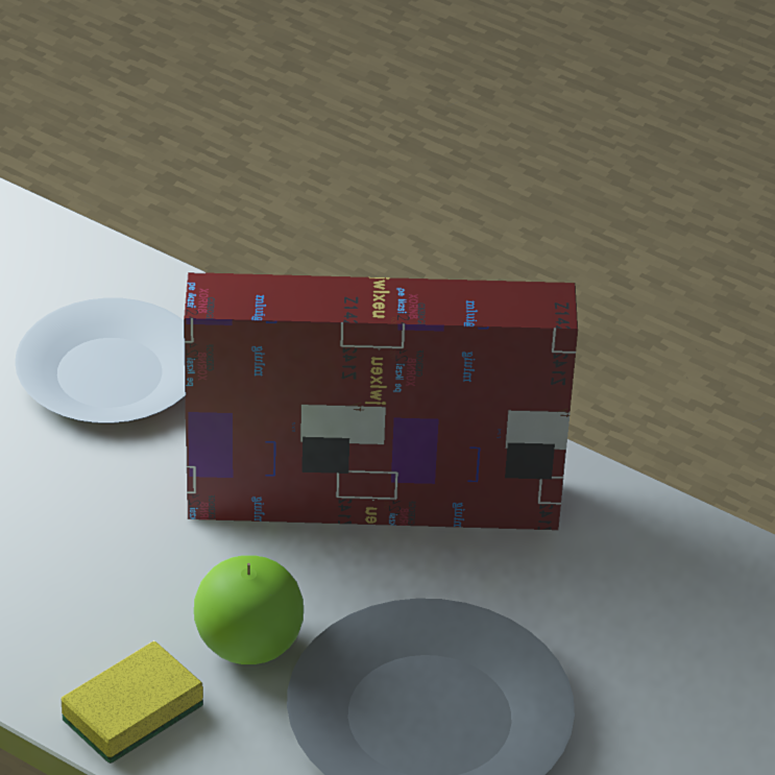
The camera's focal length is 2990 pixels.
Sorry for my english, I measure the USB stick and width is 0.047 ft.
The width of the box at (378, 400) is 0.9 ft.
